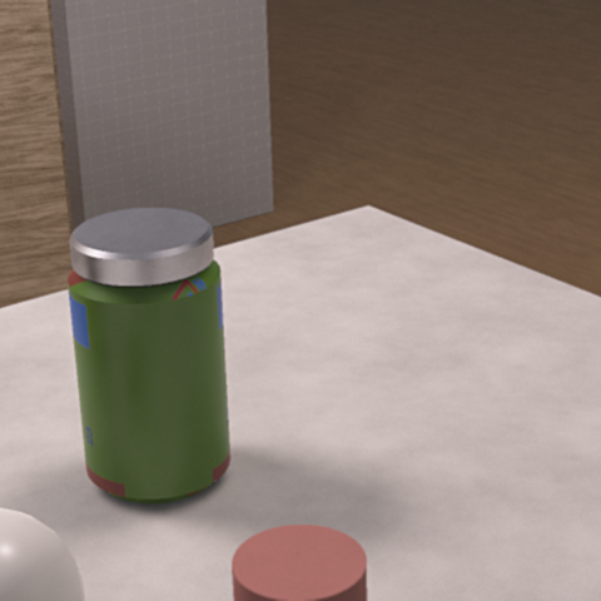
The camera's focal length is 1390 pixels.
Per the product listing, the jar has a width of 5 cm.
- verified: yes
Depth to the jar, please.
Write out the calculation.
True size ≈ 5.0 cm (from the question)
Opposite edges: (75, 359), (224, 351)
Apparent size = sqrt((224 - 75)^2 + (359 - 351)^2) = 149 px
Depth = focal length * true size / apparent size = 1390 * 5.0 / 149 = 46.6 cm
